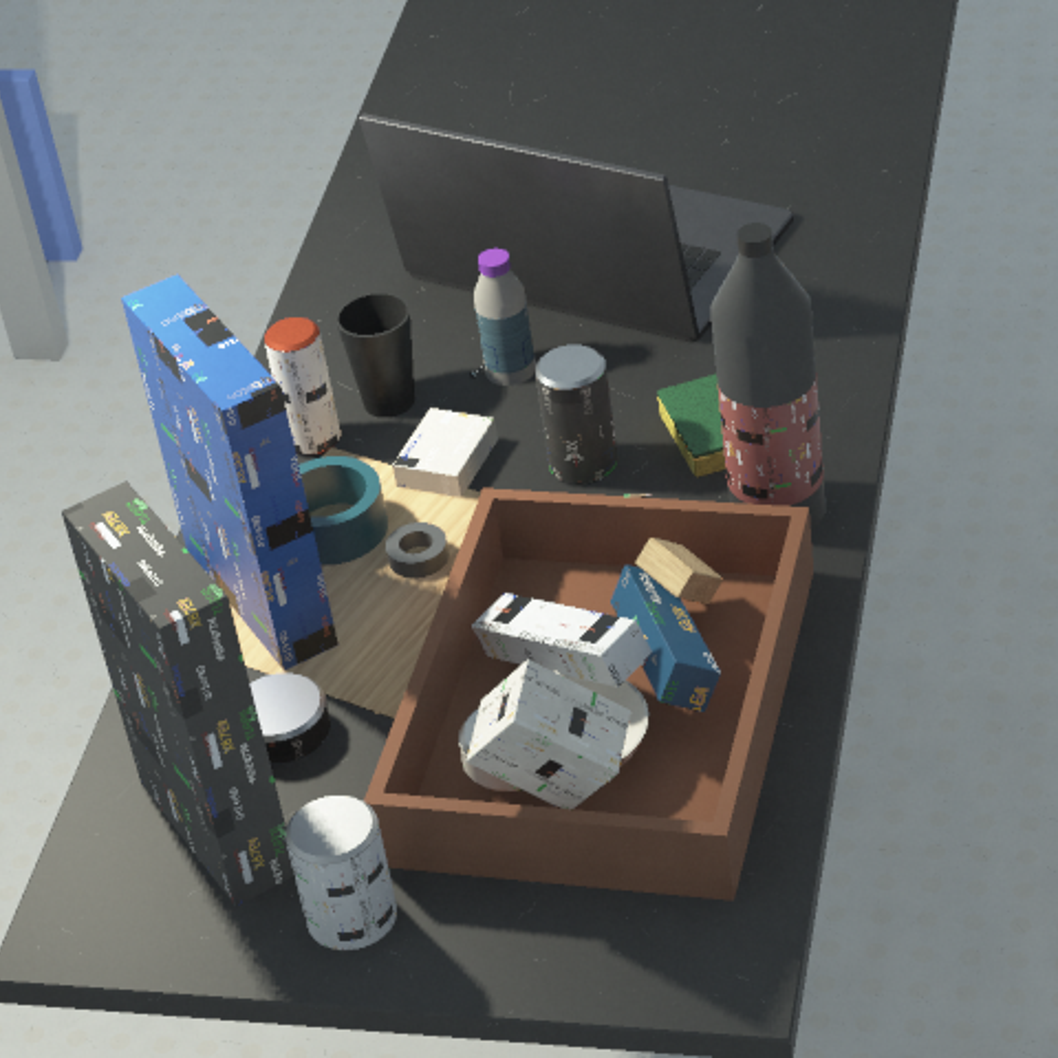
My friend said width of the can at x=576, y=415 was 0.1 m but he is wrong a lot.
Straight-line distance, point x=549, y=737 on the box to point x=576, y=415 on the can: 0.5 m.
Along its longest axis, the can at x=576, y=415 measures 0.13 m.
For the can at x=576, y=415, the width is 0.06 m.
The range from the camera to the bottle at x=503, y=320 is 2.81 m.
